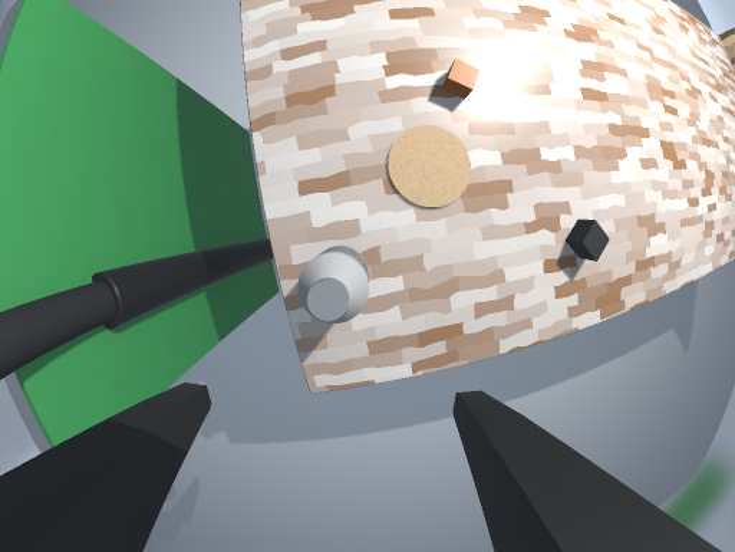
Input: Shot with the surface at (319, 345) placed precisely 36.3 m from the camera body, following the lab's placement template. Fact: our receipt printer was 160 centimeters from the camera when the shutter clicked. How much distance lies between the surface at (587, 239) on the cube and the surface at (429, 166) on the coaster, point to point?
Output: 22 centimeters
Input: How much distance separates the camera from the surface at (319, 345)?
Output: That 36.3 m doesn't fit this picture. I'd estimate 36.3 centimeters.
